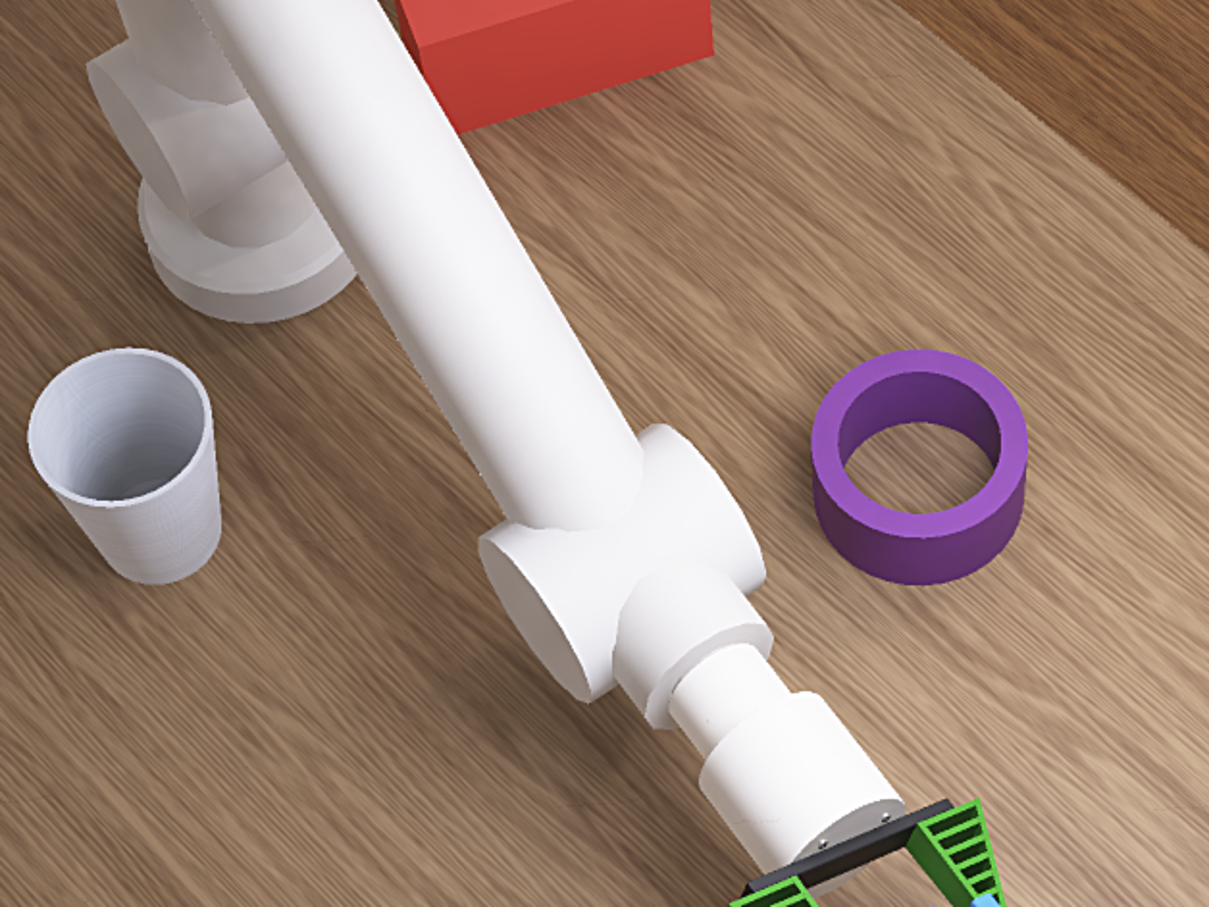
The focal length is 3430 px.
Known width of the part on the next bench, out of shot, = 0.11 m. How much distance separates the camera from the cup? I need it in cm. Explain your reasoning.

Actual span: about 11.2 cm
Endpoints: (71, 364), (213, 549)
Span in the image = sqrt((213 - 71)^2 + (549 - 364)^2) = 233 px
Distance from the camera = focal length * actual span / span in the image = 3430 * 11.2 / 233 = 164.9 cm
